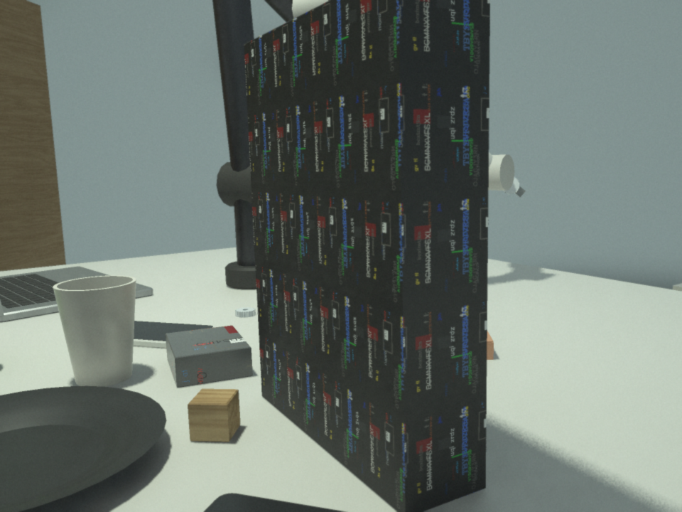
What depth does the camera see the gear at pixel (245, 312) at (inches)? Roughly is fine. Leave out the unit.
31
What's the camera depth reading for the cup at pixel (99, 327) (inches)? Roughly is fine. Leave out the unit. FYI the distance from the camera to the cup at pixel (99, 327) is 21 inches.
21
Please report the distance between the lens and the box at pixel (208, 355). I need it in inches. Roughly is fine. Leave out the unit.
21
